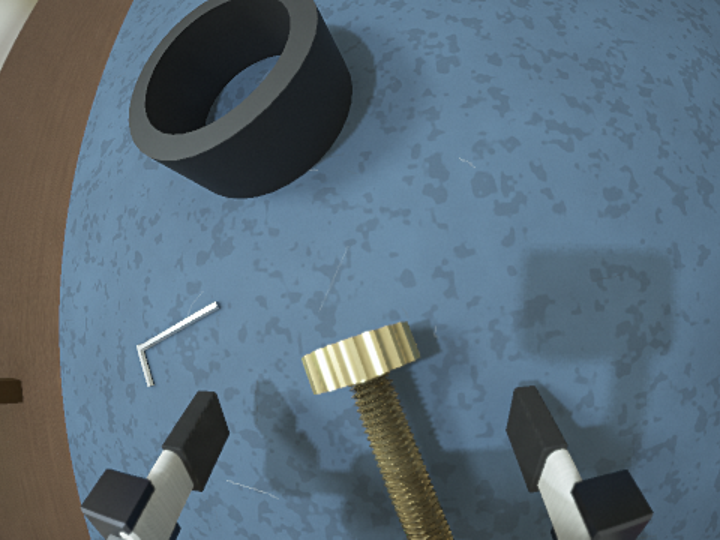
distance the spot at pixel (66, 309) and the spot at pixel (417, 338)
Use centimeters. I get 23.6 cm.
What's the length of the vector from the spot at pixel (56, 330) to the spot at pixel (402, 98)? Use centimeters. They're about 168.8 cm apart.
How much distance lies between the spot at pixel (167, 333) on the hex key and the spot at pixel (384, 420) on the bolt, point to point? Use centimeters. About 11.9 cm, straight-line.
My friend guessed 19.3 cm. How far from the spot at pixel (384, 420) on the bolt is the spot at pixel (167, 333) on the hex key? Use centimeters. roughly 11.9 cm
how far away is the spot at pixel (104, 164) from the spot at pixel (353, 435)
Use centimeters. Estimated: 23.7 cm.
